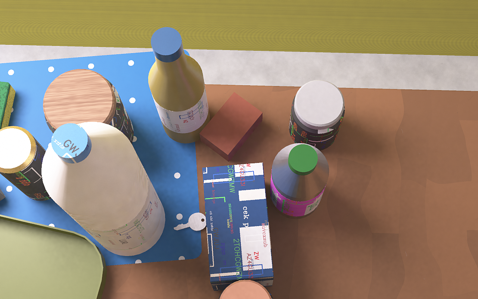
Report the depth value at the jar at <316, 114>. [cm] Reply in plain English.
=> Maybe 85.2cm.
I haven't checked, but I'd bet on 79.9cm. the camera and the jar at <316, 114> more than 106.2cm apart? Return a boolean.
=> False
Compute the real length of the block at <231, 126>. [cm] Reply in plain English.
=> Looks like 7.3cm.
